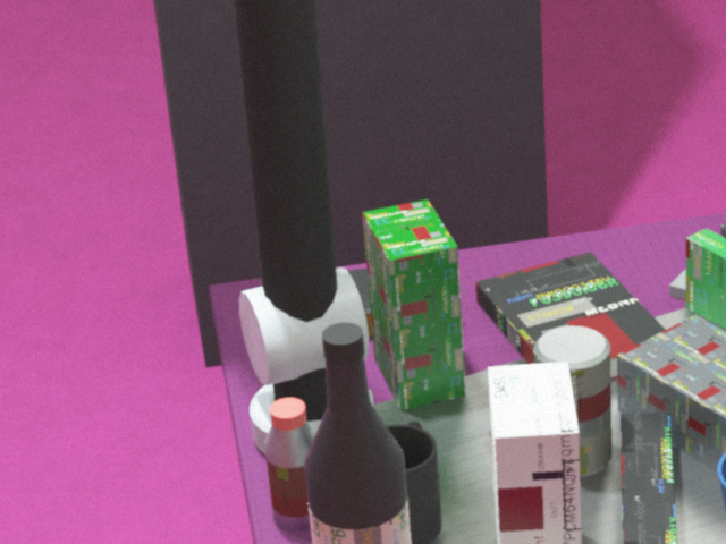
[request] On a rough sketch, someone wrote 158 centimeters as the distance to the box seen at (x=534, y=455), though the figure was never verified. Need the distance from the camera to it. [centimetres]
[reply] 164
